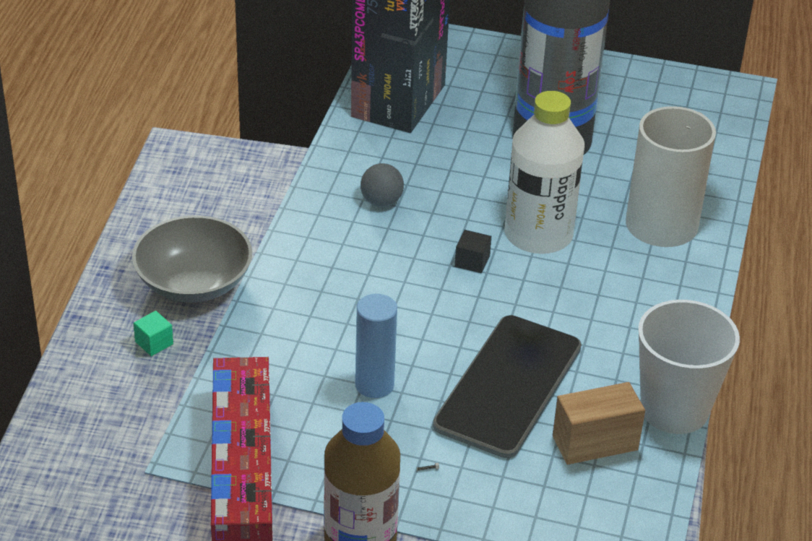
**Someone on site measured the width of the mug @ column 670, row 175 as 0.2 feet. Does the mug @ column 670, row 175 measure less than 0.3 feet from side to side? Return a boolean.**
True

